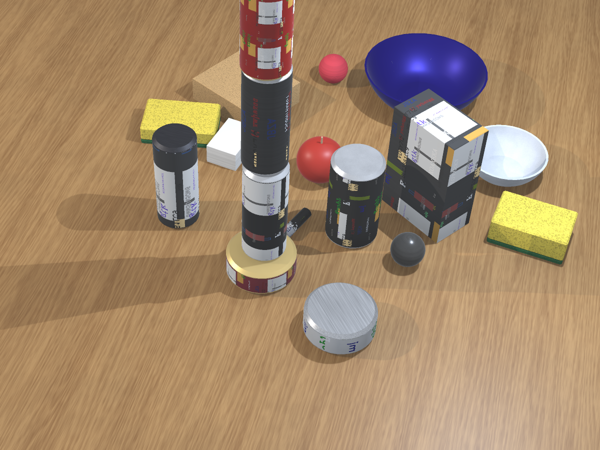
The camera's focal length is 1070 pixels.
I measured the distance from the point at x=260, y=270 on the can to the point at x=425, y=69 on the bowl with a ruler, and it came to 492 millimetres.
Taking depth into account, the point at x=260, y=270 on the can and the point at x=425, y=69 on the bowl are 492 millimetres apart.
